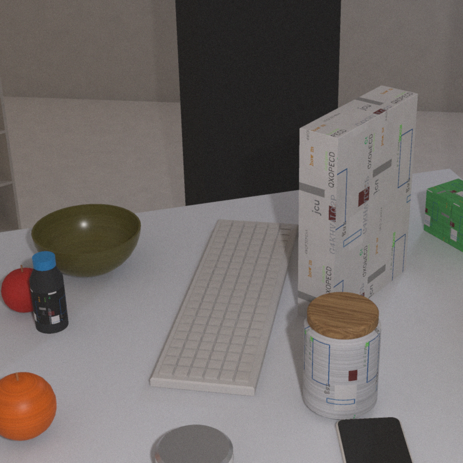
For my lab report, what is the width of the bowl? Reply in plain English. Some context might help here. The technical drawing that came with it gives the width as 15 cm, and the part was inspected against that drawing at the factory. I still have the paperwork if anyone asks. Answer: 15 cm
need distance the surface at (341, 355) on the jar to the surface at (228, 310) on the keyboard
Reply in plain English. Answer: Straight line: 27 cm.
